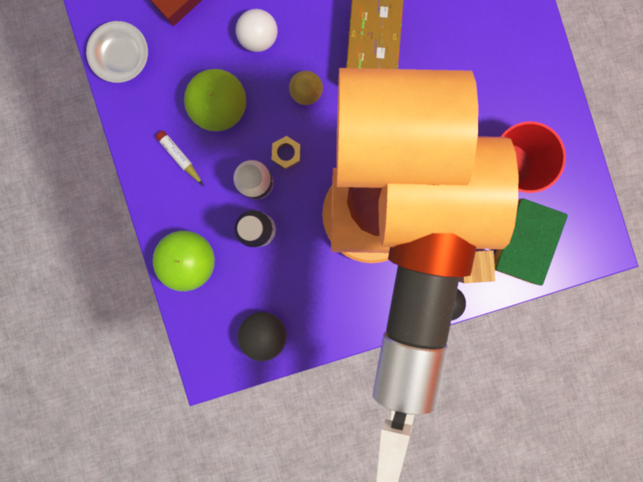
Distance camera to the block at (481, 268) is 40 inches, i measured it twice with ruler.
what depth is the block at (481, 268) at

It's 40 inches away.

